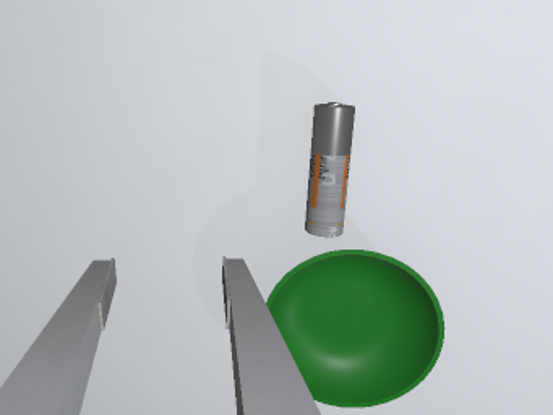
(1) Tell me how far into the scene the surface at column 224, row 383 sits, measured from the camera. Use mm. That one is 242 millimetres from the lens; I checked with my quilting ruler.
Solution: 242
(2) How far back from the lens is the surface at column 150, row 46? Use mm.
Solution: 192
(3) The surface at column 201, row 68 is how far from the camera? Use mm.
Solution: 195
